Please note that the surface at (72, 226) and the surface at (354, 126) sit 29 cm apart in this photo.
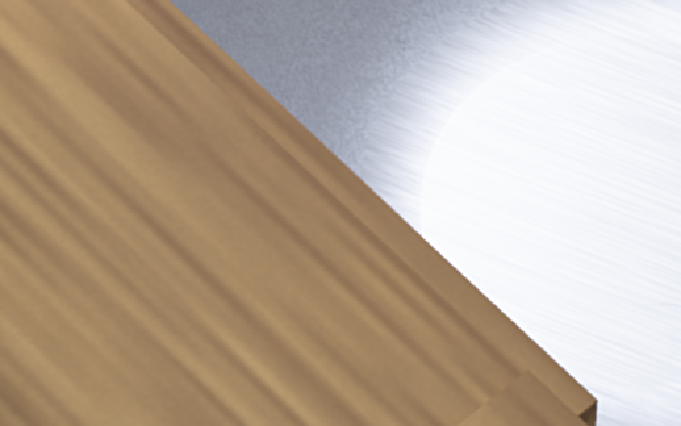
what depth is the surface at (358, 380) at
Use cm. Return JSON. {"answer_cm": 61.6}
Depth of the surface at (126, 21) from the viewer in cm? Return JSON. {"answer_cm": 64}
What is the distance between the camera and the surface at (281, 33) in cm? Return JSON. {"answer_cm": 91.2}
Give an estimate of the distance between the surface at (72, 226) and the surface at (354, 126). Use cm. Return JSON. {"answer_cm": 29}
